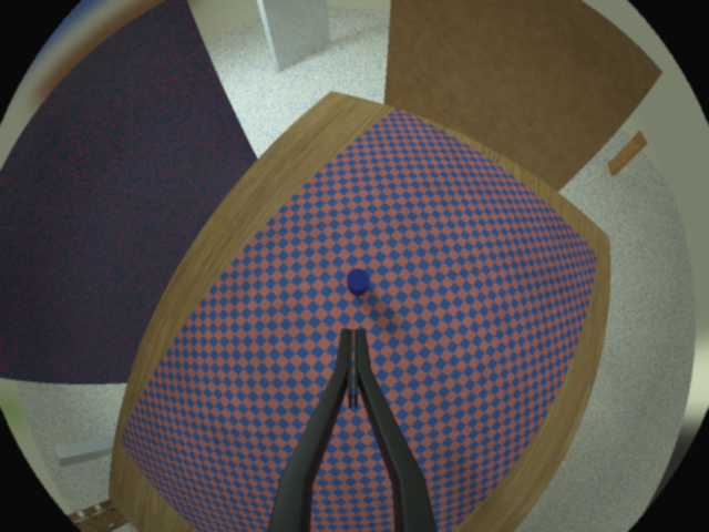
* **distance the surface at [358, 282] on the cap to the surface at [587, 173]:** 218 cm
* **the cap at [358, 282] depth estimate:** 18 cm
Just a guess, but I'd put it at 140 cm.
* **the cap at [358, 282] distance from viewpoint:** 18 cm
